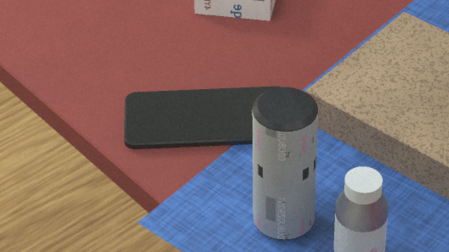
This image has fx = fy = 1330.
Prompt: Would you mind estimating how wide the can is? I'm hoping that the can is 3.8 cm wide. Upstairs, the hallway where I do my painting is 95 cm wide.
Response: 5.2 cm

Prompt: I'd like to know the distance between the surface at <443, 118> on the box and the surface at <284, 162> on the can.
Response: 19.5 cm

